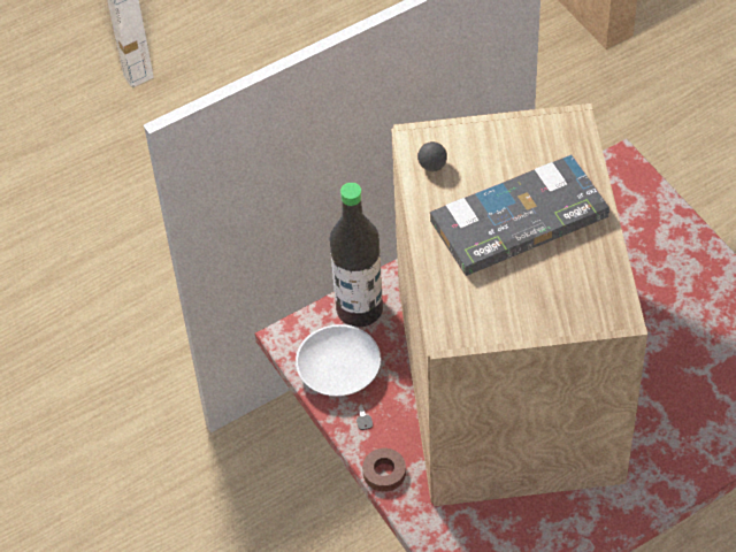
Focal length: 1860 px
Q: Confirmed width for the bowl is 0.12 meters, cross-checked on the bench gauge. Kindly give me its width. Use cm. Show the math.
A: Actual size ~ 12.0 cm (from the question)
There's nothing to calculate: the width is 12.0 cm.
